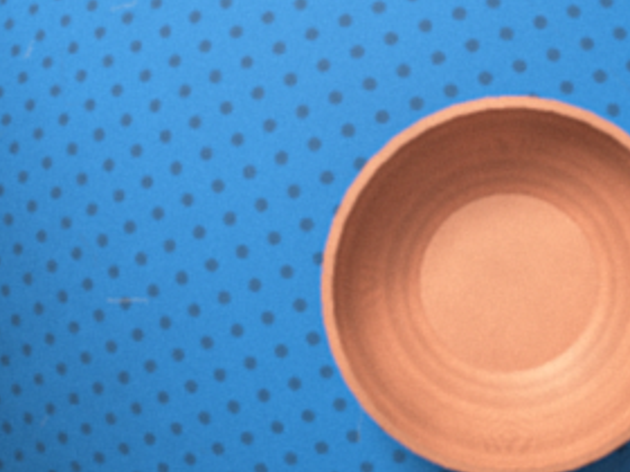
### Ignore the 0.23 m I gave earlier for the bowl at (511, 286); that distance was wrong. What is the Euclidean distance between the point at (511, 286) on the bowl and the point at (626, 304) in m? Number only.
0.038

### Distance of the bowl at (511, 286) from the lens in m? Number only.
0.232

